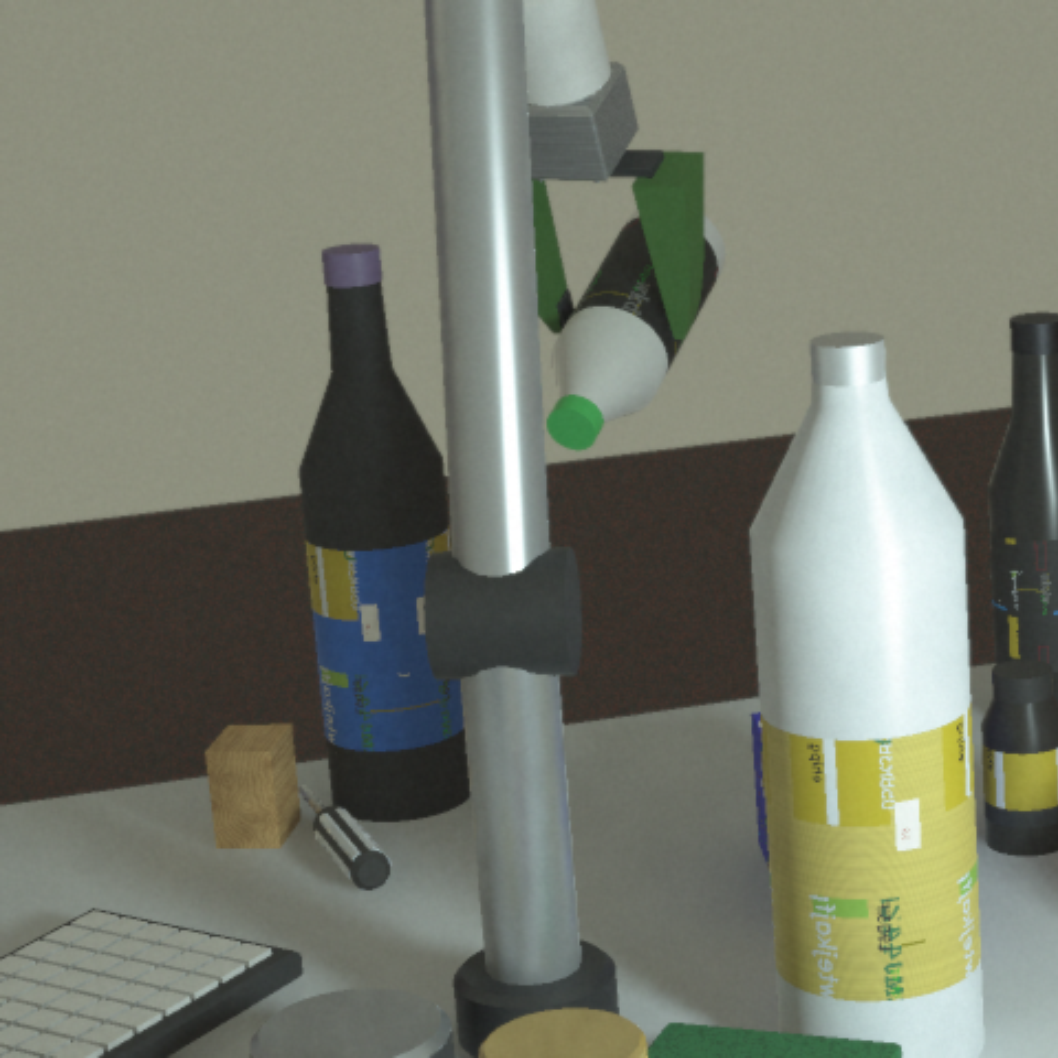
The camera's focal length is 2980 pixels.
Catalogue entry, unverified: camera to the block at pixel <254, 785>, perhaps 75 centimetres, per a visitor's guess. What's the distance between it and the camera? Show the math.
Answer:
Physical size ≈ 4.7 cm
Edge pixels: (209, 791), (297, 782)
Apparent size = √((297 - 209)² + (791 - 782)²) = 88 px
Distance from the camera = focal length · physical size / apparent size = 2980 · 4.7 / 88 = 159.2 cm
